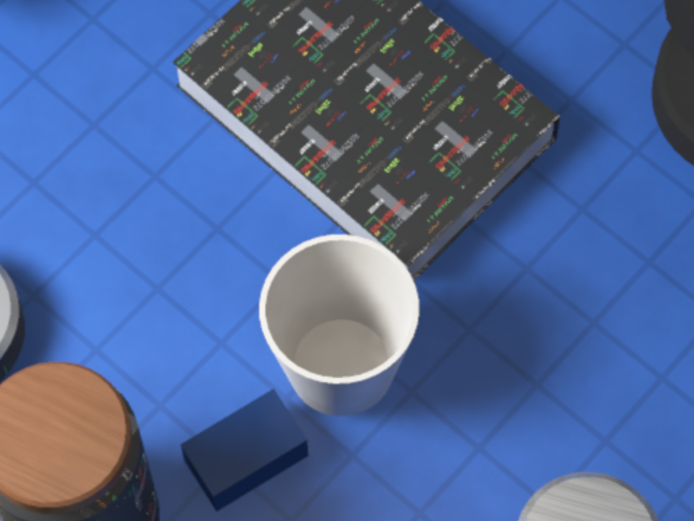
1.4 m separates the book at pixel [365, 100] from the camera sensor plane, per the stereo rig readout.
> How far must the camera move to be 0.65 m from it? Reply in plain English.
Going by the figure you gave, it's 0.75 m.
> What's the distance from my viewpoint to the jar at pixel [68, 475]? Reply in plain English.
That's 1.2 m.
